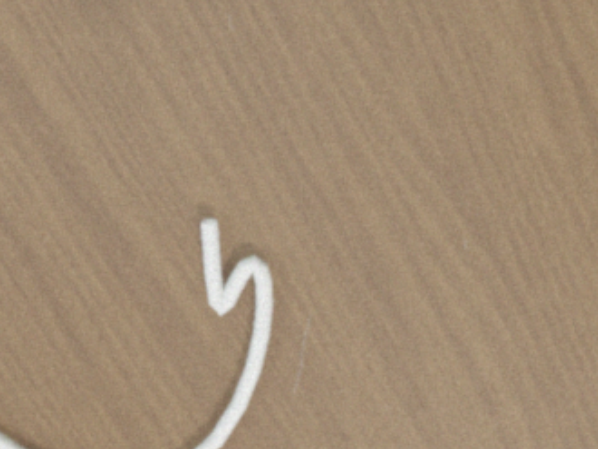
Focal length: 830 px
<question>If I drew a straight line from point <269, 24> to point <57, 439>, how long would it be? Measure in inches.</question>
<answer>Somewhere around 4.6 inches.</answer>
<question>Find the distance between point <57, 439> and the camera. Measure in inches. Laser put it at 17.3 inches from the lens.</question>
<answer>It's 17.3 inches away.</answer>
